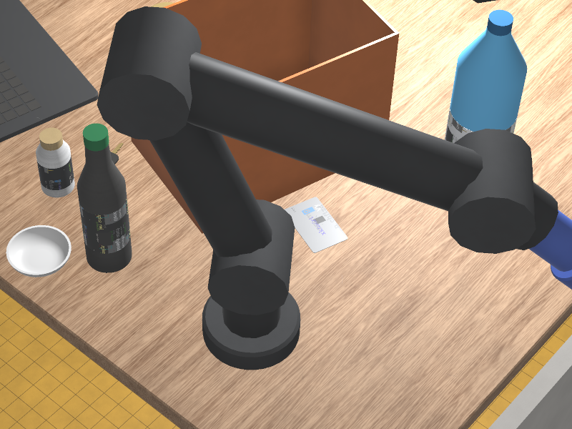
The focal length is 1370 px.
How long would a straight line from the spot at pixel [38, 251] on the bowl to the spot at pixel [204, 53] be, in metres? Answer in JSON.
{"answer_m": 0.36}
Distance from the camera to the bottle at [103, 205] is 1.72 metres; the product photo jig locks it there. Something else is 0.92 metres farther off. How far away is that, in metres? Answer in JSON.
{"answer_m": 2.64}
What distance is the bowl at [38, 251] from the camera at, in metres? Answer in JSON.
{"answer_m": 1.84}
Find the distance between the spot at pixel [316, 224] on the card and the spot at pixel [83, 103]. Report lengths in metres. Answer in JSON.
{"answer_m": 0.41}
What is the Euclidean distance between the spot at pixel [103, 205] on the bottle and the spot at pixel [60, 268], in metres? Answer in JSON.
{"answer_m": 0.13}
